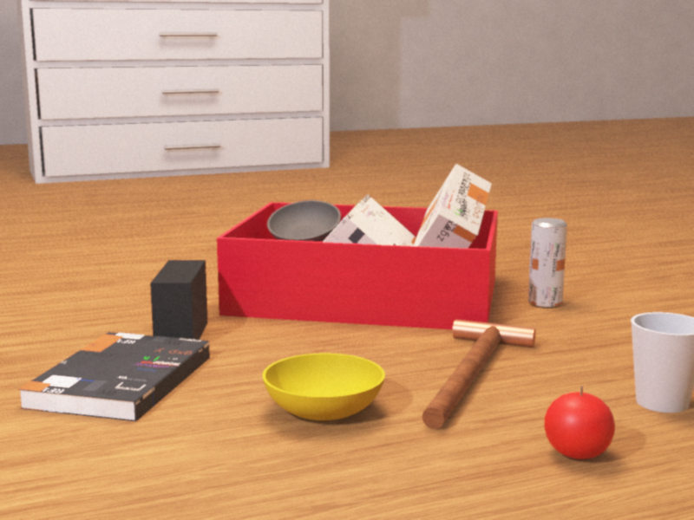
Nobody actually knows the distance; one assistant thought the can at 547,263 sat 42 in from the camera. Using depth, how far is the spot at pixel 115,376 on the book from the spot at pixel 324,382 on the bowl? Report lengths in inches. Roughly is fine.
That's roughly 10 in.
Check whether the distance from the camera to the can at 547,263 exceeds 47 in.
Yes.
